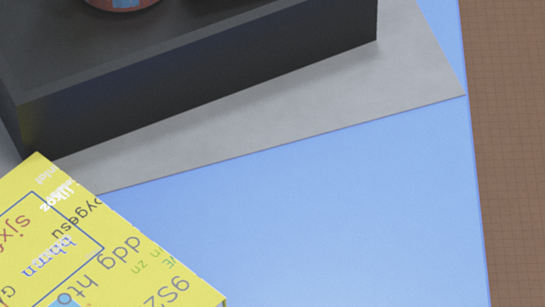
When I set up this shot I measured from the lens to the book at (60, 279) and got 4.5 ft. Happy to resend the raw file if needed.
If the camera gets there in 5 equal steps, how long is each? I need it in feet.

0.9 ft

